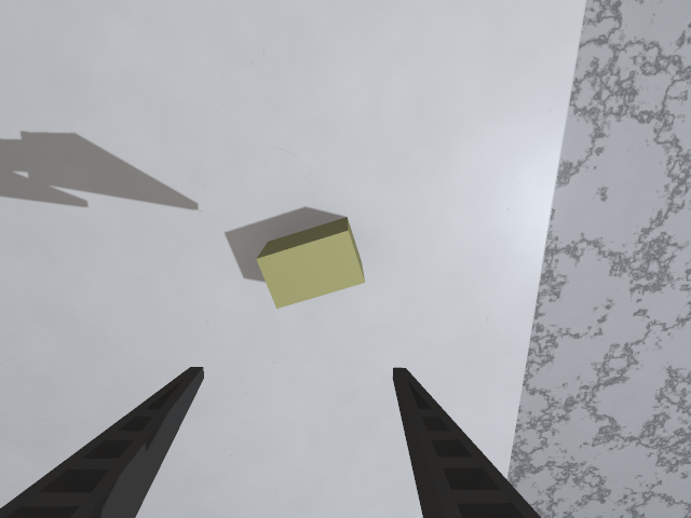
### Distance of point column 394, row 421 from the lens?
32.4 centimetres

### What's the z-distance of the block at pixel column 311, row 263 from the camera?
23.7 centimetres

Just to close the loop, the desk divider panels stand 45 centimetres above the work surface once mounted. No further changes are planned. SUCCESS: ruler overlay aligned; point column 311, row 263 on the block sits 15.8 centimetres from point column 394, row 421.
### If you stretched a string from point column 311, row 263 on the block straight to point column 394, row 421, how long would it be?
15.8 centimetres

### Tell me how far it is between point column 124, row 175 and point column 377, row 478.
29.5 centimetres

